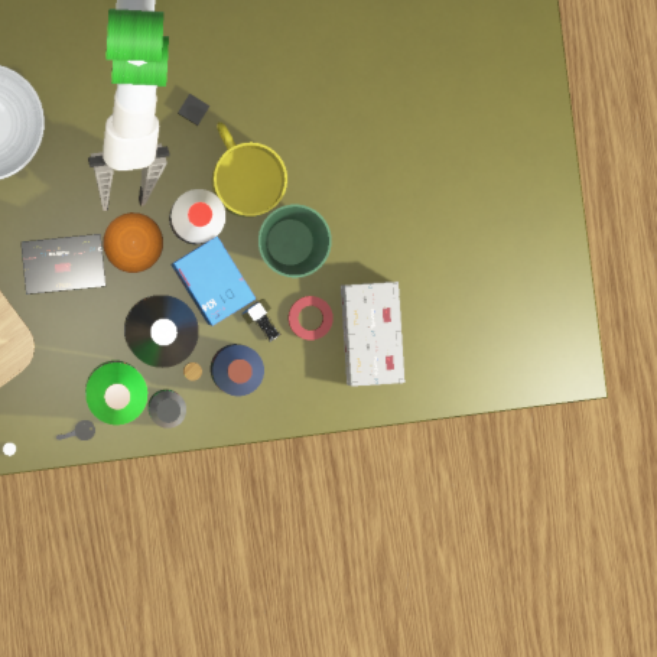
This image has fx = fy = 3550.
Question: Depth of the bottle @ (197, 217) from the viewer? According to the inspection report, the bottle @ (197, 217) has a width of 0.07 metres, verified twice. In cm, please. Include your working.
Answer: Real size = 7.0 cm (your figure)
Opposite edges: (169, 216), (224, 216)
Size in the image = 224 - 169 = 55 px
Depth = focal length · real size / size in the image = 3550 · 7.0 / 55 = 451.8 cm
